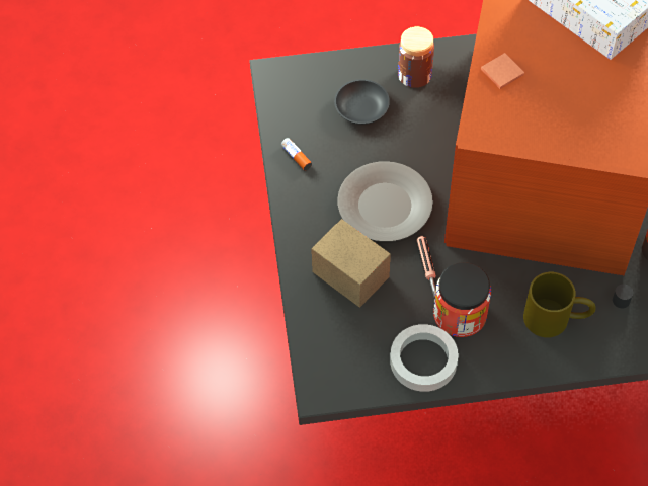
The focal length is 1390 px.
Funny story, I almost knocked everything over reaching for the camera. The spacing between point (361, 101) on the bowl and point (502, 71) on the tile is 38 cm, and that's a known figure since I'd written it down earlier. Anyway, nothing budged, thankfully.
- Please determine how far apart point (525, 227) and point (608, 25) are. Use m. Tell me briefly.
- It comes to 0.33 meters.
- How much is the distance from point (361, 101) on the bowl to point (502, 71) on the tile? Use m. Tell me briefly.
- It comes to 0.38 meters.
